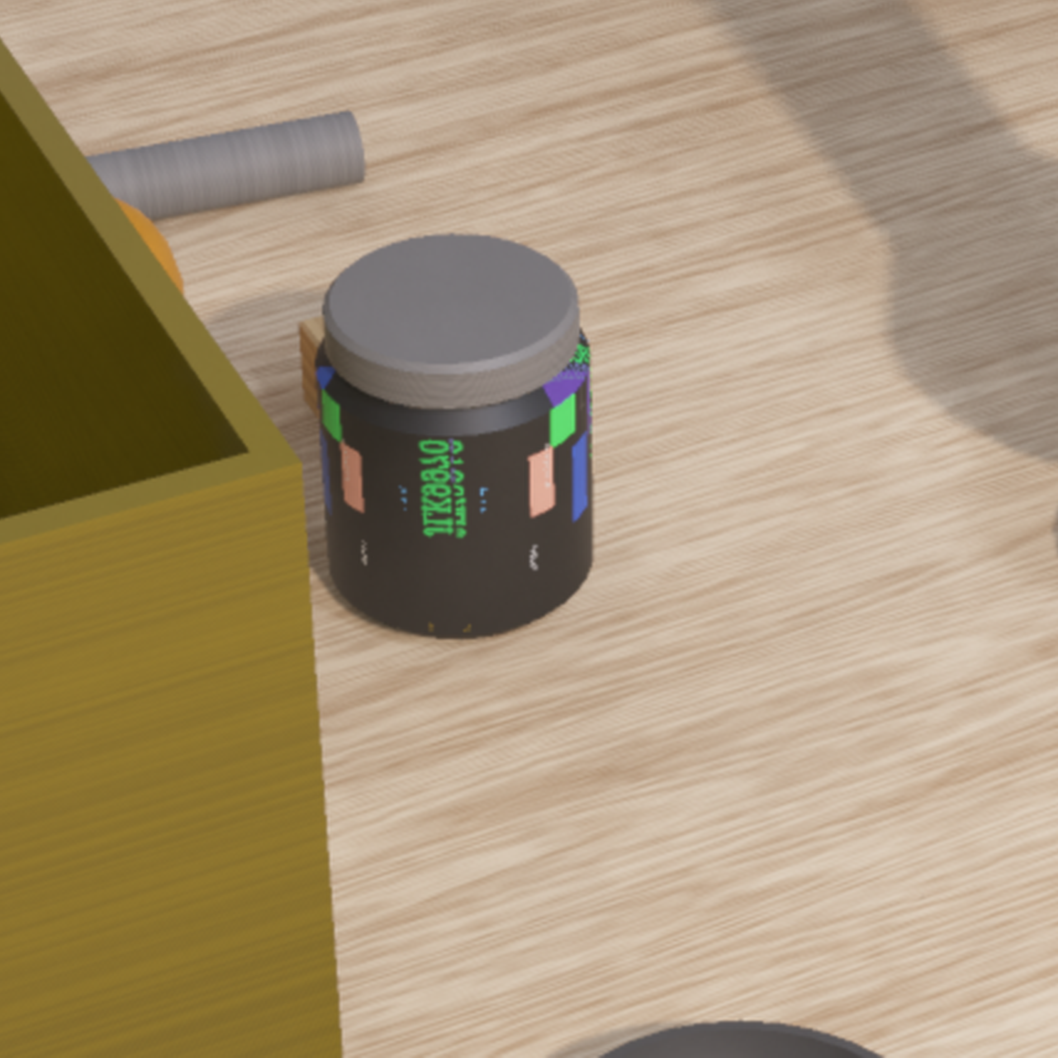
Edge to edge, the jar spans 7 cm.
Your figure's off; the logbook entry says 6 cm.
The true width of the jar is 6 cm.
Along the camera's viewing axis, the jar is 80 cm out.
